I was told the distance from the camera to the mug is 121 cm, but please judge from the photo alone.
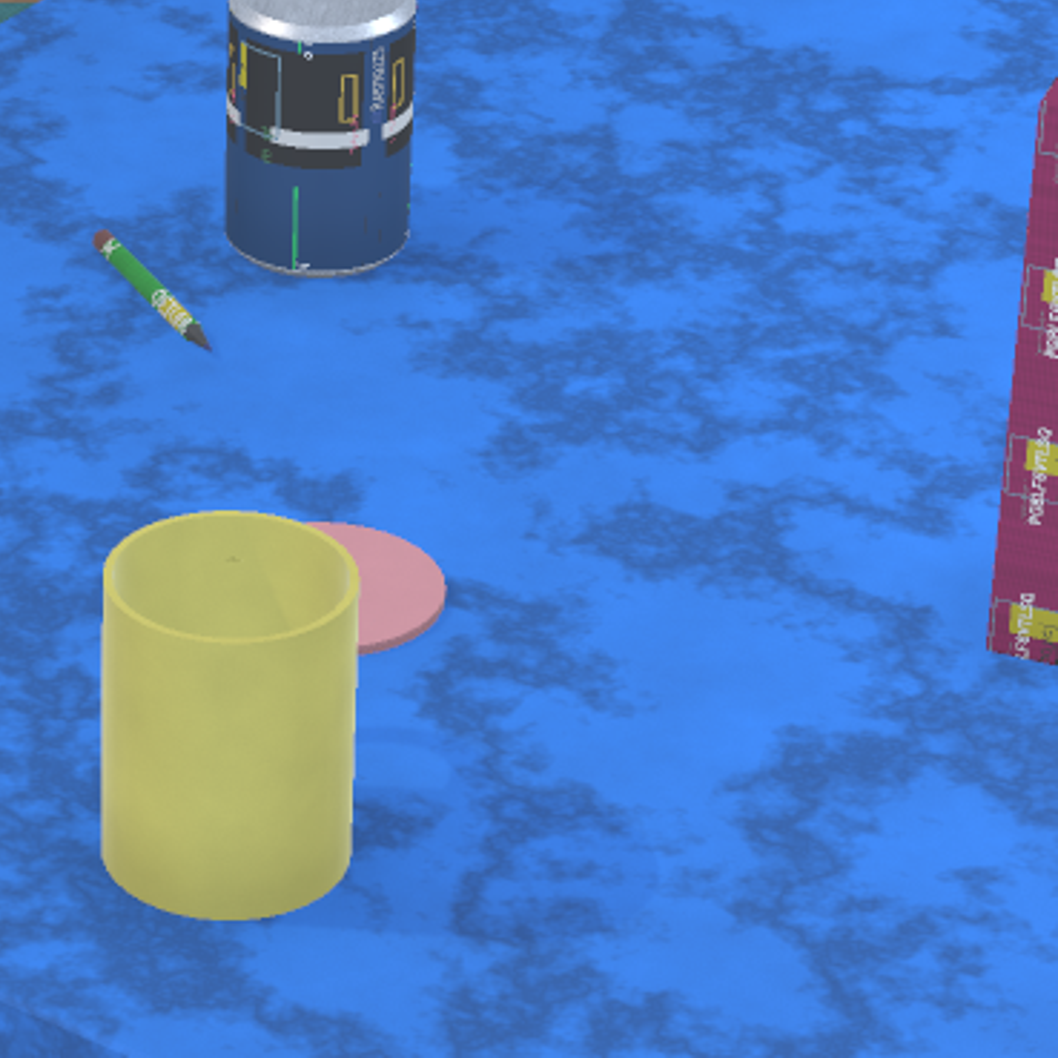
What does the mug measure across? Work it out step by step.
Depth ≈ 174.3 cm
Opposite edges: (105, 713), (354, 717)
Apparent size = √((354 - 105)² + (717 - 713)²) = 249 px
Focal length ≈ 5400 px
Physical size = depth · apparent size / focal length = 174.3 · 249 / 5400 = 8.0 cm
